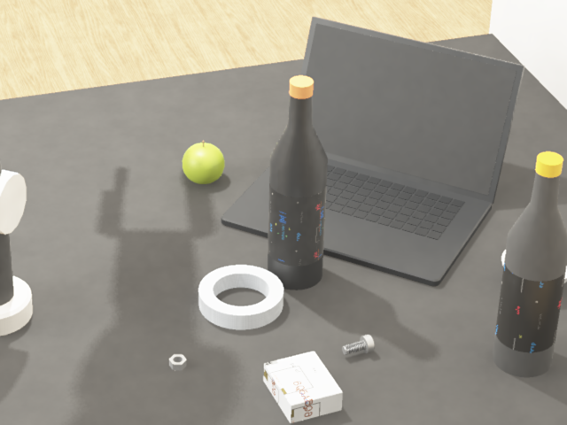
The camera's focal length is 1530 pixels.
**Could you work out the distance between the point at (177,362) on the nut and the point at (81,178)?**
roughly 0.47 m

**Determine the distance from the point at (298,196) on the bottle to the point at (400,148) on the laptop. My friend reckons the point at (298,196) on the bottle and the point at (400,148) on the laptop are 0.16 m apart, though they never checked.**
roughly 0.35 m

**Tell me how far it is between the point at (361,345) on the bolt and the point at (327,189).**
roughly 0.37 m

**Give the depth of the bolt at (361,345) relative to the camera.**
roughly 1.96 m

